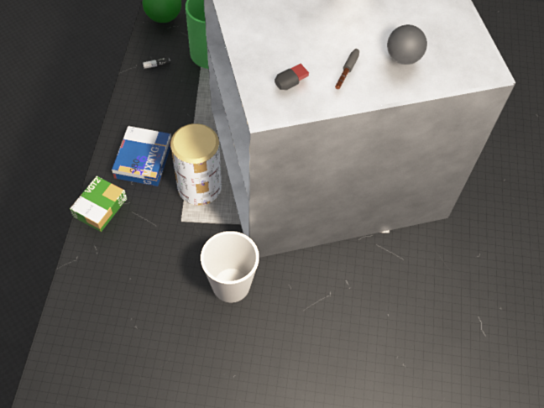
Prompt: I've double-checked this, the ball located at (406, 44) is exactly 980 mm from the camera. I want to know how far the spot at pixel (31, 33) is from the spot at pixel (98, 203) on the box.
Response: ~1643 mm

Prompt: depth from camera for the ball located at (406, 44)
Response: 980 mm

